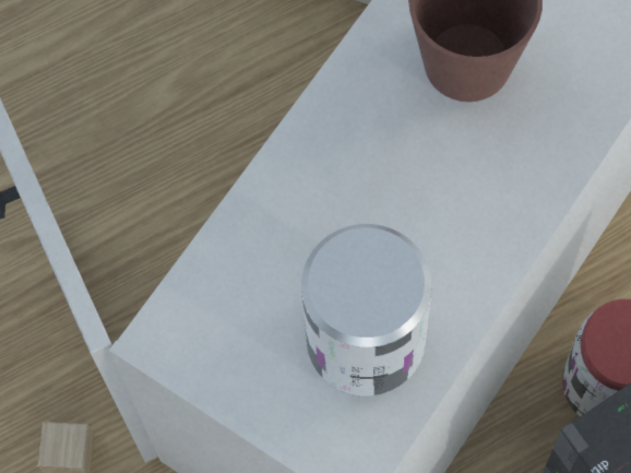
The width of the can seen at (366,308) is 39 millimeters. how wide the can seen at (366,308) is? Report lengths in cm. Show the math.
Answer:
Physical size = 3.9 cm (given)
So the width is 3.9 cm.
